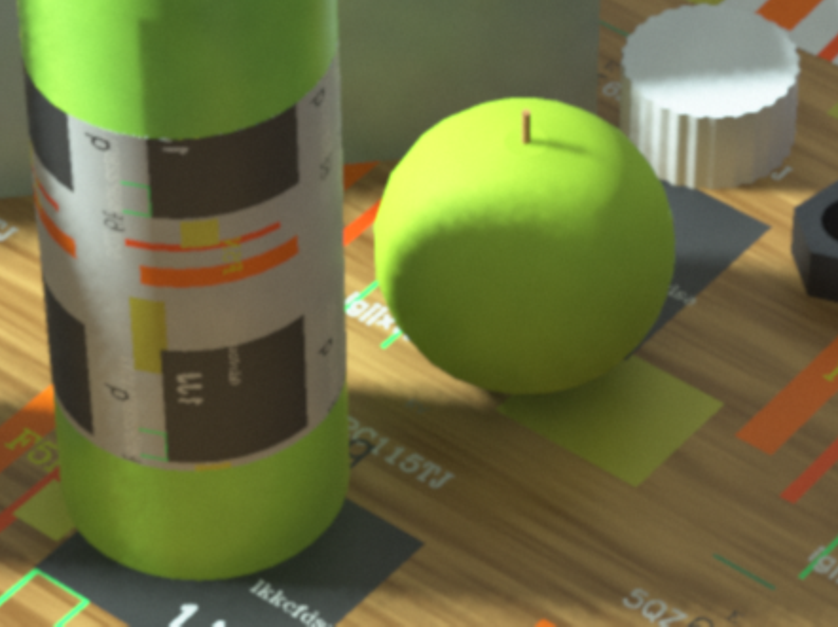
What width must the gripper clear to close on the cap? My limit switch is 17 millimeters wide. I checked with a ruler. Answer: 50 millimeters
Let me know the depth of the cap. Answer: 1178 millimeters
